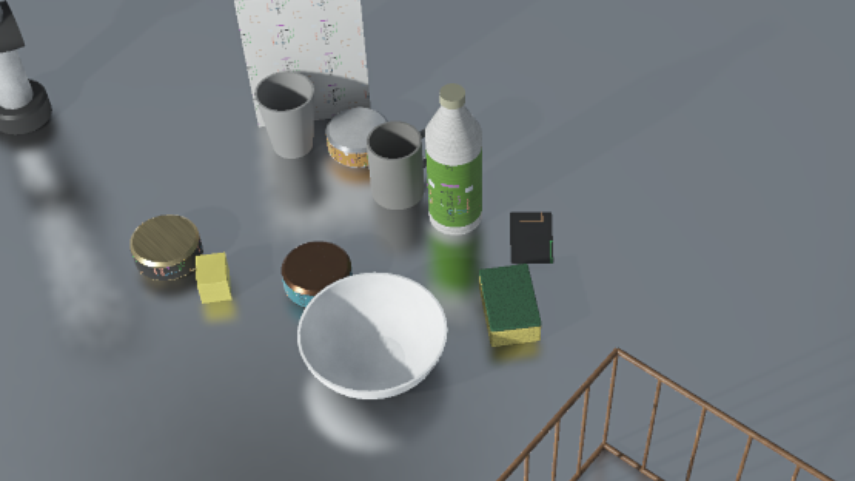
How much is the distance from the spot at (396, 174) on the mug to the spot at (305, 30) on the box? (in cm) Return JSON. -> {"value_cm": 22}
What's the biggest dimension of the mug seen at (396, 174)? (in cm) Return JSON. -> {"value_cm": 11}
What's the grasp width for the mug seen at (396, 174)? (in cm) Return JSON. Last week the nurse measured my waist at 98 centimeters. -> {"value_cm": 7}
